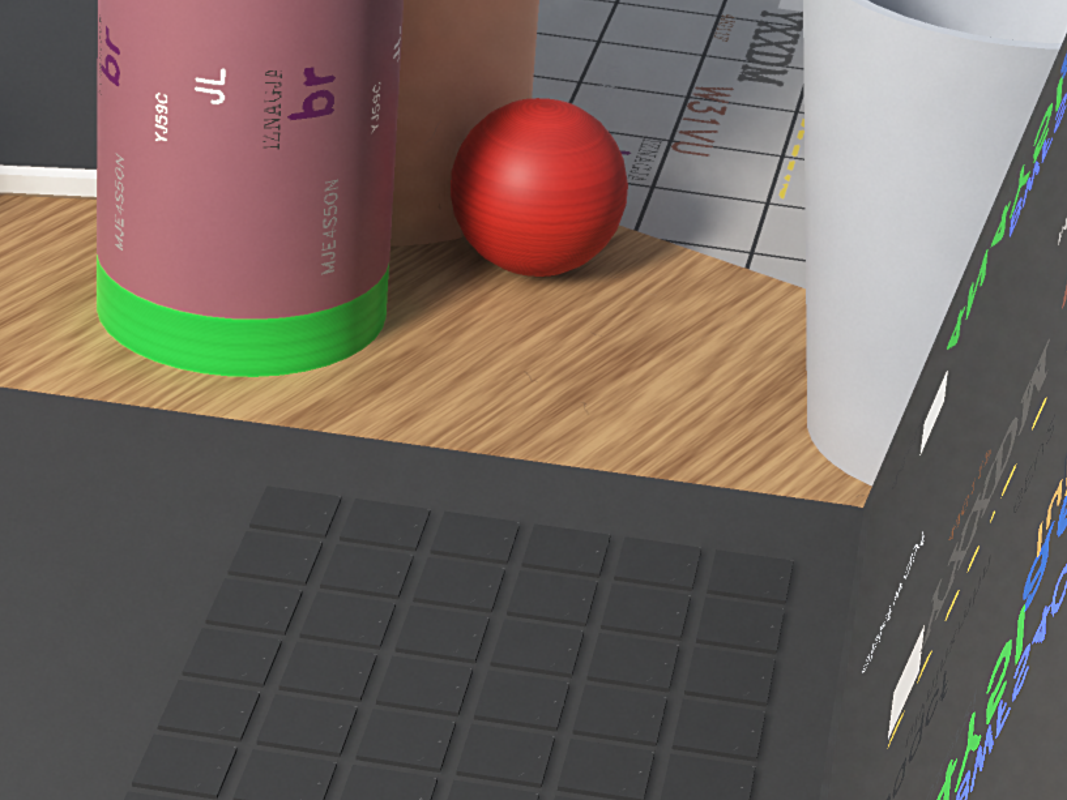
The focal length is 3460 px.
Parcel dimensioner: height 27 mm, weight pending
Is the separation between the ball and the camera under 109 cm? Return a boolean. true
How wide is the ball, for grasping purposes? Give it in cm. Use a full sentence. The true width of the ball is 4.2 cm.
